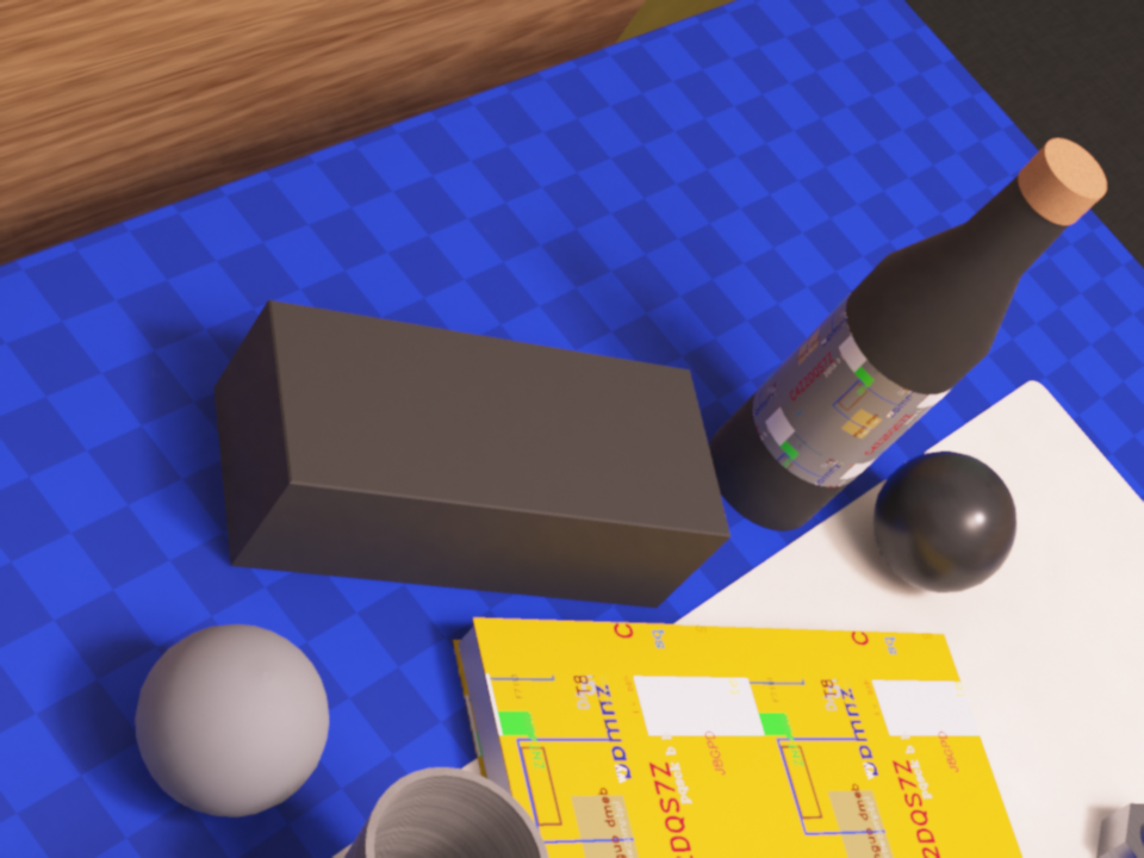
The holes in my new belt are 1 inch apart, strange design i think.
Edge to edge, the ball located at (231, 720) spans 2.6 inches.
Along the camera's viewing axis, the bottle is 33.3 inches out.
